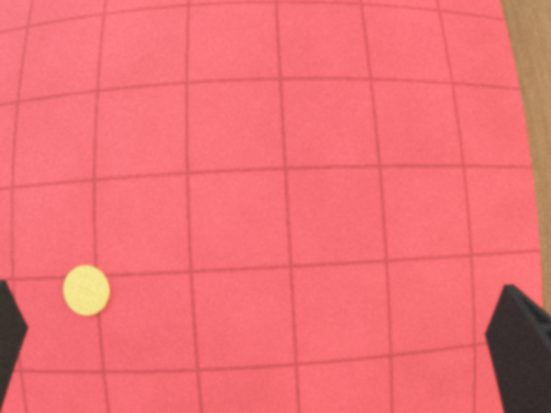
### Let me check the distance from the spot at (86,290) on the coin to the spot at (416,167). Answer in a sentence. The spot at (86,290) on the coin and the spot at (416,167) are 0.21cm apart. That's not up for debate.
Roughly 17.3cm. The 0.21cm figure must have the wrong number or unit.

